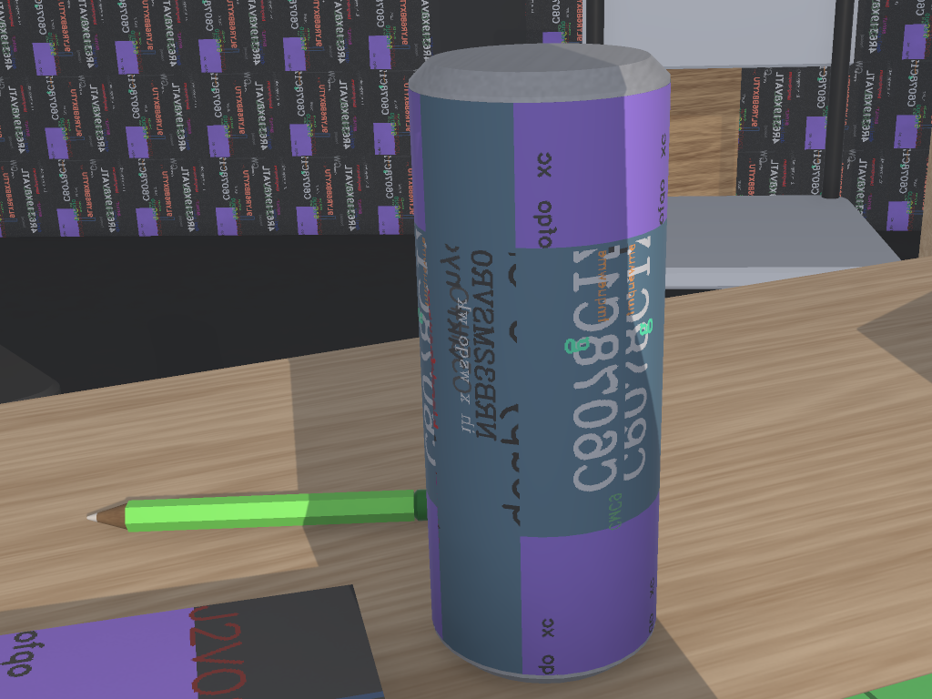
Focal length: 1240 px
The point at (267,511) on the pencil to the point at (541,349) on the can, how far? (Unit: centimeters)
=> 13
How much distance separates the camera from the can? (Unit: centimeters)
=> 24.4
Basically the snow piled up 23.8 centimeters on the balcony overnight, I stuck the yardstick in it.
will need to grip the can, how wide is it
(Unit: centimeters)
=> 5.1
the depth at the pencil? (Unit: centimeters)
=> 34.4
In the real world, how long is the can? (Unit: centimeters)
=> 13.7
